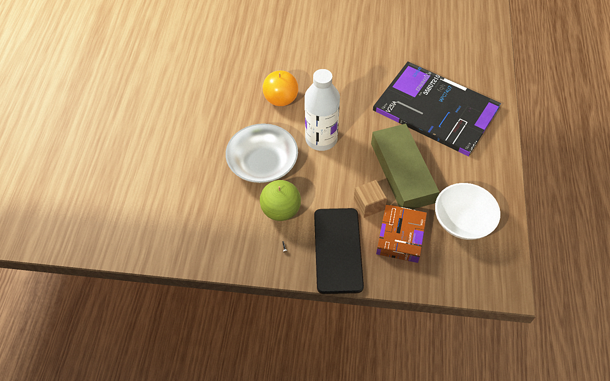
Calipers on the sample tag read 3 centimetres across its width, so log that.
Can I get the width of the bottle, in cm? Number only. 5.5
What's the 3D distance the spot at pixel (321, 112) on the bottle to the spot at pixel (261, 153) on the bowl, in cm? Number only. 14.6
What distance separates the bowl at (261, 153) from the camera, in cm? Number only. 110.5
